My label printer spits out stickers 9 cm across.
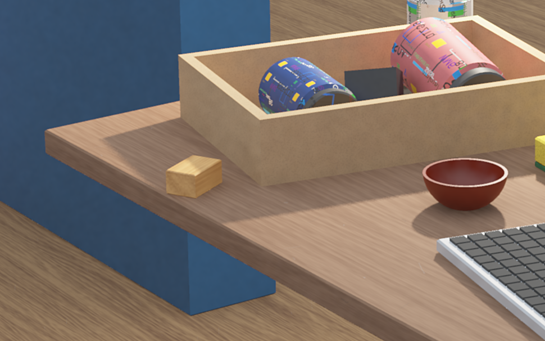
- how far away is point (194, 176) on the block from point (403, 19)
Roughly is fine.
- About 402 cm.
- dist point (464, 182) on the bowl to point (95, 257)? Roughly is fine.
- About 247 cm.
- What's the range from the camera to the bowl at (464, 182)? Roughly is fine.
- About 269 cm.
